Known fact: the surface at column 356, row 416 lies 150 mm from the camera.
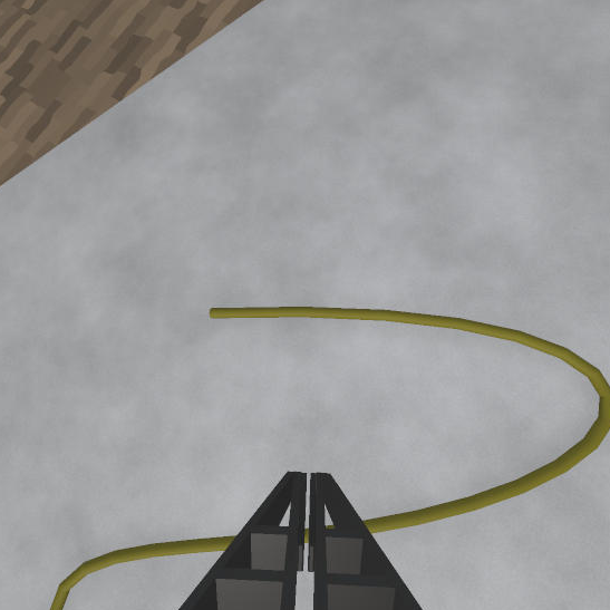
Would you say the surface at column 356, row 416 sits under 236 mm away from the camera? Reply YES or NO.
YES
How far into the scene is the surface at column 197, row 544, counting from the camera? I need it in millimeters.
143 mm
